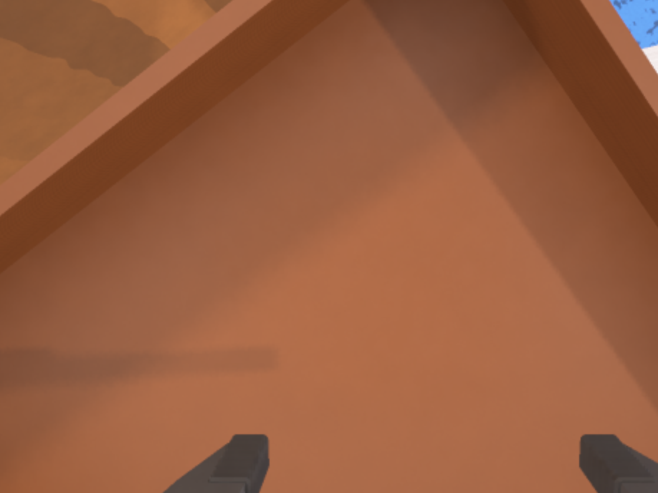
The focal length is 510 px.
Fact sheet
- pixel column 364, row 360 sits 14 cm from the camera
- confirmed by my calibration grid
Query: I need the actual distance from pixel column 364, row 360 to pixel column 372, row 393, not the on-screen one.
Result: It comes to 1 cm.
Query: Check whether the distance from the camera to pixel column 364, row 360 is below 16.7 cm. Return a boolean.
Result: True
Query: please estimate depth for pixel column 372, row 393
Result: The depth is 14.1 cm.
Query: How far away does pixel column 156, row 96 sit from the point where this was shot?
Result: Depth: 10.8 cm.
